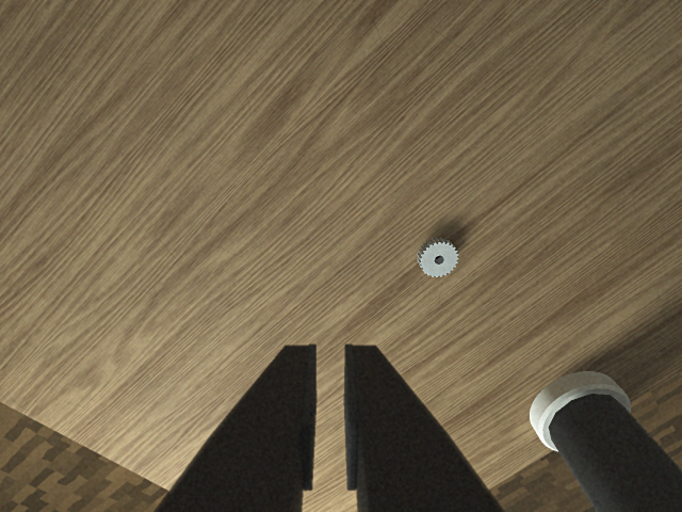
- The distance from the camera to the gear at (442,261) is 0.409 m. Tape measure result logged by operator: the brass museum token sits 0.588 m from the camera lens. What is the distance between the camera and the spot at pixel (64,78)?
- 0.326 m
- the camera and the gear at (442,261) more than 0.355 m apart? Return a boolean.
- True
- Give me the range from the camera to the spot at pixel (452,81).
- 0.347 m
